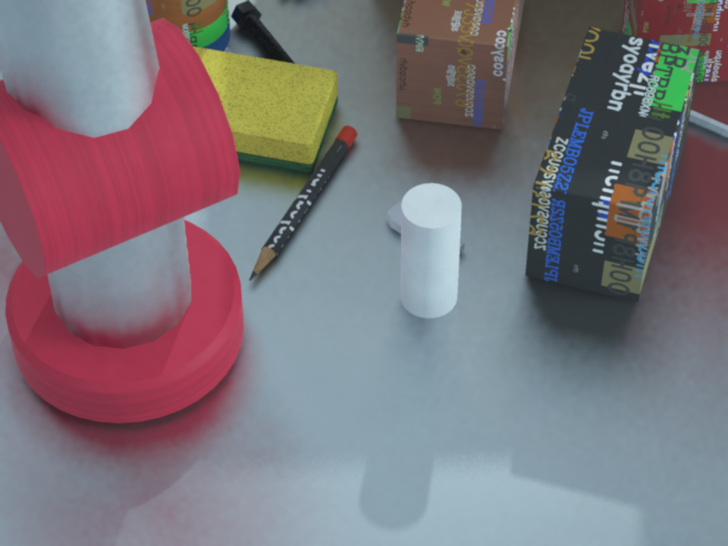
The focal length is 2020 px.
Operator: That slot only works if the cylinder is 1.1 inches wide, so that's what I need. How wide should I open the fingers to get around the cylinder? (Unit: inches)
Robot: 1.2
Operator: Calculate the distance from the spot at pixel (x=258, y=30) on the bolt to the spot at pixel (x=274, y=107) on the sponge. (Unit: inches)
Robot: 3.3
